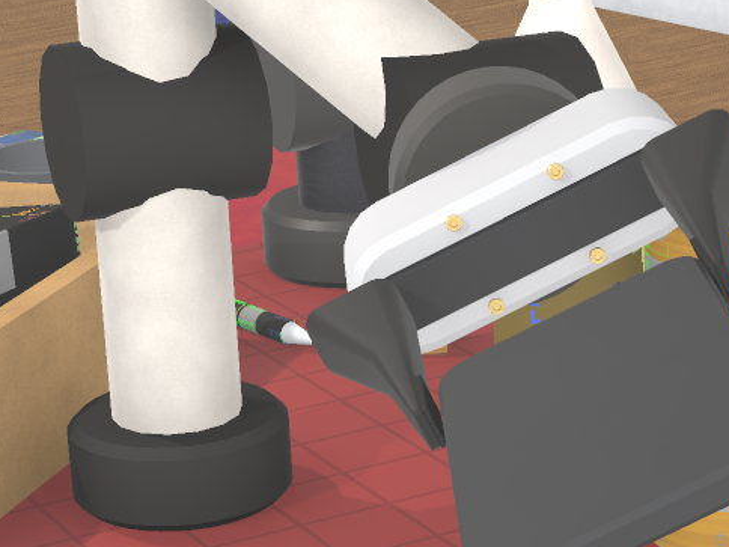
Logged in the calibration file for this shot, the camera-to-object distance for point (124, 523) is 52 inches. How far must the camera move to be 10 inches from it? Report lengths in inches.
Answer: 42 inches.
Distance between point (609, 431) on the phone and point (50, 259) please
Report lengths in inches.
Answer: 32.3 inches.
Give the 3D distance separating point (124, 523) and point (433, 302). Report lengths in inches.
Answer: 14.4 inches.
